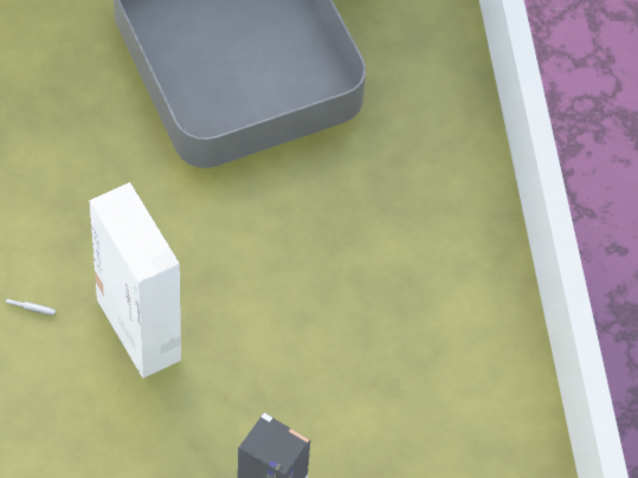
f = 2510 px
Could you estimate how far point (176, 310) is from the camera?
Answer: Approximately 2.21 meters.
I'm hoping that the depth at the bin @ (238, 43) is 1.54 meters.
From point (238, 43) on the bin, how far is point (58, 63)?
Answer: I'd say 0.18 meters.
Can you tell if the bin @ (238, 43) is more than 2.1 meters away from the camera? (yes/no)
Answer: yes
